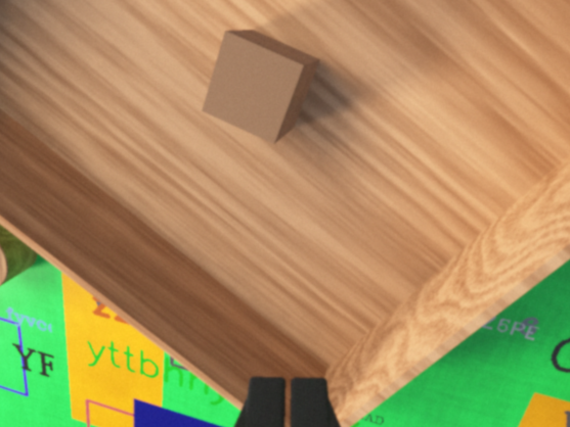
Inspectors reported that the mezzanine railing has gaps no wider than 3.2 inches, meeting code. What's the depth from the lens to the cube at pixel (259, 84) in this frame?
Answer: 6.5 inches
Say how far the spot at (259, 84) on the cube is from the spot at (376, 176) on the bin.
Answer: 2.5 inches
